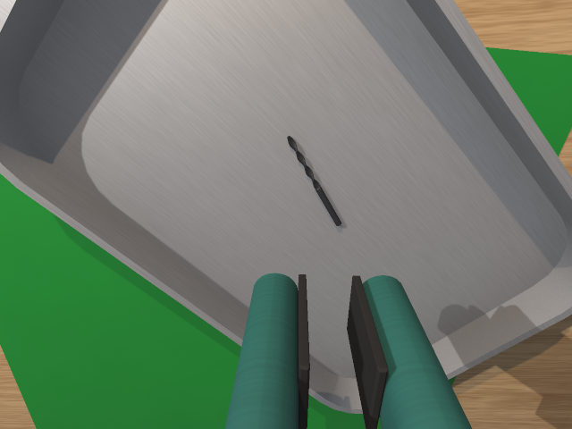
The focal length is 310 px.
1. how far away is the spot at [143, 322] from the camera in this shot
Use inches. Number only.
7.9
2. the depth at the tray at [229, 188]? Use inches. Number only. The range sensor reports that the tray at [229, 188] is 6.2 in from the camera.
6.2
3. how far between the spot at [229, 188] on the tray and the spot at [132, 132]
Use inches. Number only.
2
